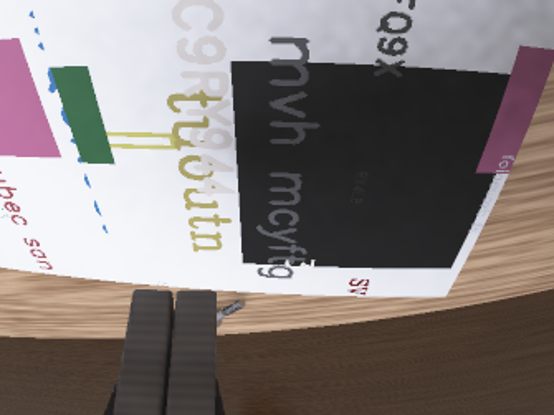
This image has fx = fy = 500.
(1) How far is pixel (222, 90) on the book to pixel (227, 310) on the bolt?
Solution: Straight line: 171 mm.
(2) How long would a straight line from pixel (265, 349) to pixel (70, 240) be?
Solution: Roughly 2239 mm in a straight line.
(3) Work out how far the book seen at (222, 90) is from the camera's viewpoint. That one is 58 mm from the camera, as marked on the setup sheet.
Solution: 58 mm, going by the figure you gave.
